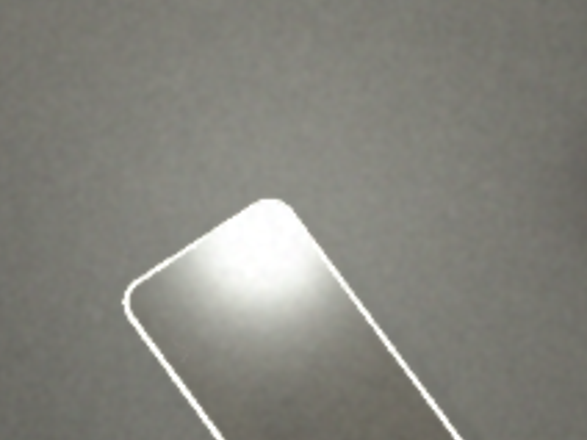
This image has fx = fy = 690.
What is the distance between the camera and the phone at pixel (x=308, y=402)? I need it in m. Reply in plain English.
About 0.26 meters.
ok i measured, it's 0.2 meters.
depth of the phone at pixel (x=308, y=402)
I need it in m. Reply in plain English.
You said it's 0.2 meters.
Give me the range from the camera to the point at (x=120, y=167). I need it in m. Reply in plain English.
0.23 meters from the camera.
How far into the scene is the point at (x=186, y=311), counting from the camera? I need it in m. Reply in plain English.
That's 0.21 meters.
